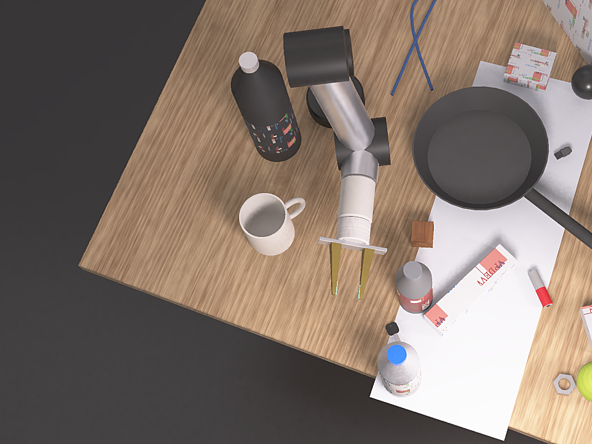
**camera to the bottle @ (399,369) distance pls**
Close to 157 centimeters.

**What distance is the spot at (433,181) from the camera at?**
About 183 centimeters from the camera.

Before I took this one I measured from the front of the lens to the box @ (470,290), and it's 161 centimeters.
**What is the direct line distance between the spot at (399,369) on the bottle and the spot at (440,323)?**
It comes to 16 centimeters.

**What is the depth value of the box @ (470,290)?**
The depth is 161 centimeters.

